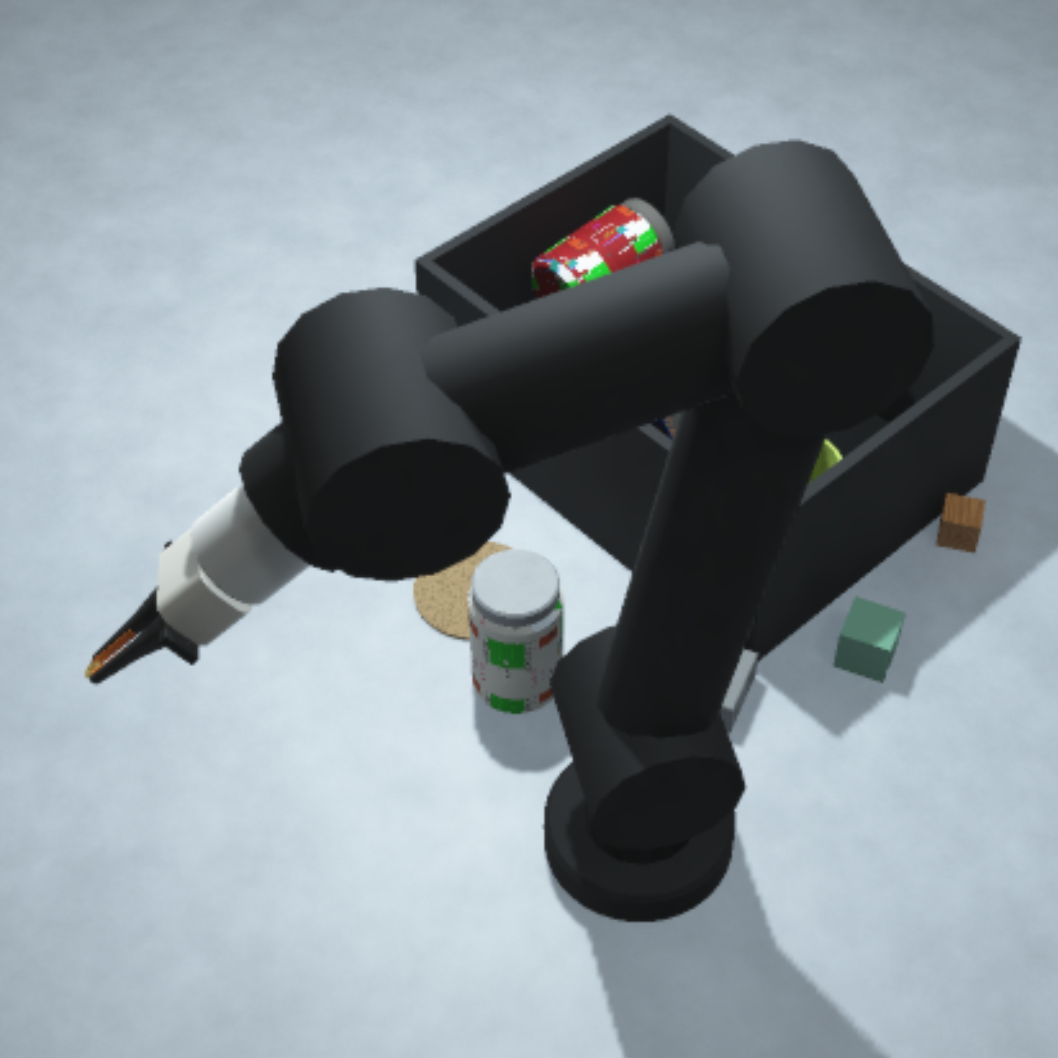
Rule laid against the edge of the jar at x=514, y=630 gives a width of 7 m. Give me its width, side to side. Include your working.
7 m can't be right, so I'll go by the picture.
Distance from the camera ≈ 134.9 cm
Edge pixels: (471, 631), (561, 631)
Size in the image = 561 - 471 = 90 px
Focal length ≈ 1820 px
Actual size = distance from the camera × size in the image / focal length = 134.9 × 90 / 1820 = 6.7 cm
